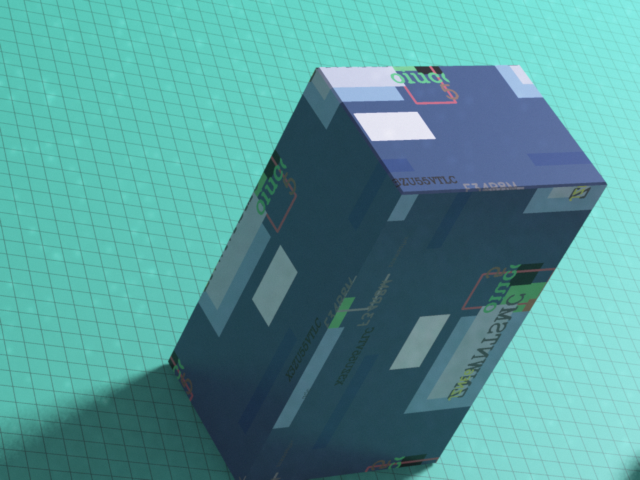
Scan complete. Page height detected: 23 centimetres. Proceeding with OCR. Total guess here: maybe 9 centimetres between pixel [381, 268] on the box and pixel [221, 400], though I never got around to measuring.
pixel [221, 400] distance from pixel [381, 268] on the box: 11 centimetres
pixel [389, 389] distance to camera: 95 centimetres
